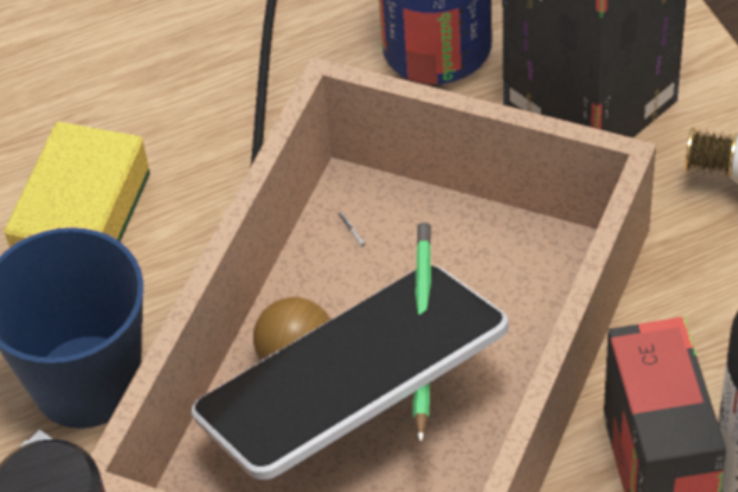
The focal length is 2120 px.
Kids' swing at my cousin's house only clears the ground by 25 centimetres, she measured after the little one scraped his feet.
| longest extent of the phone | 16 centimetres. |
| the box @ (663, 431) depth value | 102 centimetres. |
